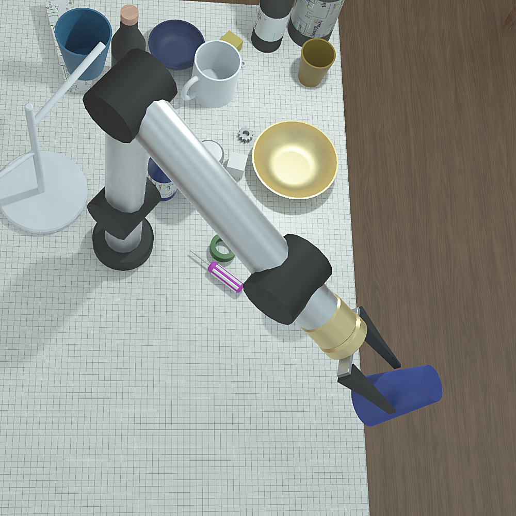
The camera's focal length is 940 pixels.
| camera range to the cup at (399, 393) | 1.32 m |
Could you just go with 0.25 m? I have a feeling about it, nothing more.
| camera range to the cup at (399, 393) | 1.32 m |
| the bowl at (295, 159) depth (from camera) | 1.77 m |
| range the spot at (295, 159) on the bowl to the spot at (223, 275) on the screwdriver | 0.28 m |
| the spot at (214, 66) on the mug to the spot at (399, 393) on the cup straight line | 0.79 m |
